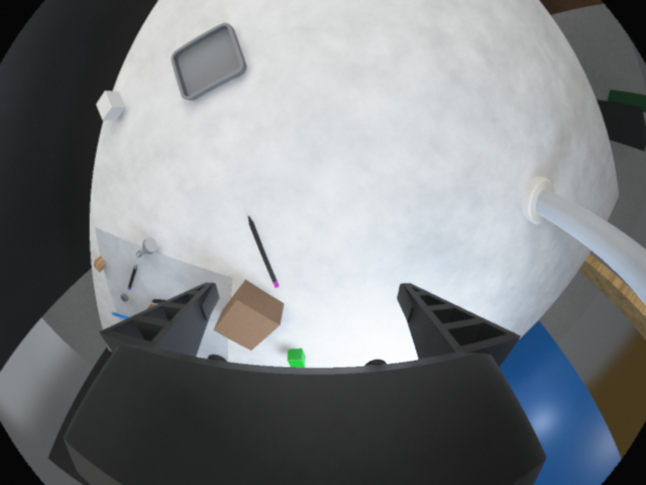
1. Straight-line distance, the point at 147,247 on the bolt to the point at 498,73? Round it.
63 cm
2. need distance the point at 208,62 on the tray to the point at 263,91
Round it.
10 cm
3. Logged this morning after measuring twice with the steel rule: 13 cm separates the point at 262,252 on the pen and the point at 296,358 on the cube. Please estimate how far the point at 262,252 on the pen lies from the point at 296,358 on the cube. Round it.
13 cm
